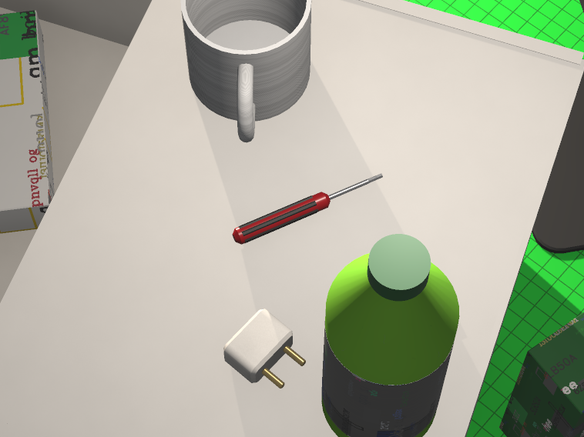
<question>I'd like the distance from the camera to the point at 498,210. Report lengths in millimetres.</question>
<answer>Roughly 920 mm.</answer>
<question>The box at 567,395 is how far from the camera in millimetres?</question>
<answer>Somewhere near 1207 mm.</answer>
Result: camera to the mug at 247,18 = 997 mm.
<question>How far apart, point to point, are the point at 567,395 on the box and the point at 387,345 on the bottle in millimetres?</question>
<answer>I get 533 mm.</answer>
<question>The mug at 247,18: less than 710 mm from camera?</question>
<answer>Nope.</answer>
